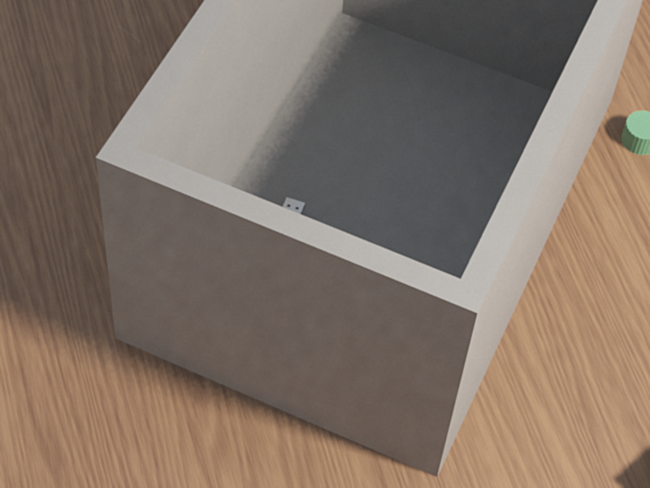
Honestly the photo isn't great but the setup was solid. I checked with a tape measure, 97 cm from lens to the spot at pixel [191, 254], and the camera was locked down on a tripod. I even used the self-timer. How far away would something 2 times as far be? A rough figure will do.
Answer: 194 cm.
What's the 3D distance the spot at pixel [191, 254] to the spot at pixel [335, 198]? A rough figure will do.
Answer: Approx. 22 cm.
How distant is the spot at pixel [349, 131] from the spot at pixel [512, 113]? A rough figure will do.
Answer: Approx. 13 cm.
